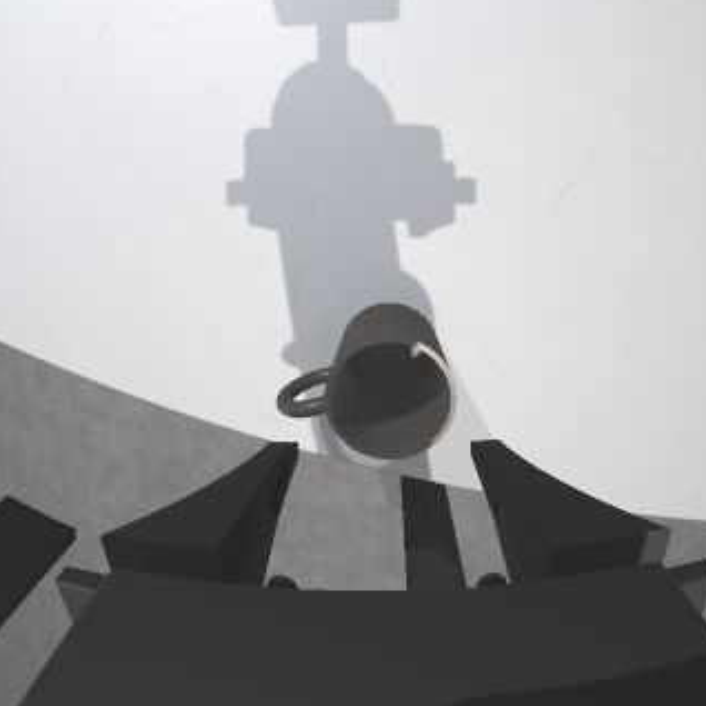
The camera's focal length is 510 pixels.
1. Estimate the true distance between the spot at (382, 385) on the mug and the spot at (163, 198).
8.1 inches
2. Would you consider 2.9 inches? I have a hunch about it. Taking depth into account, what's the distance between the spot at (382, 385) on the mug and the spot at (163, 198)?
8.1 inches
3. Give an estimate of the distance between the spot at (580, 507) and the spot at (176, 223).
12.9 inches
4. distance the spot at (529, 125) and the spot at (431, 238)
4.1 inches
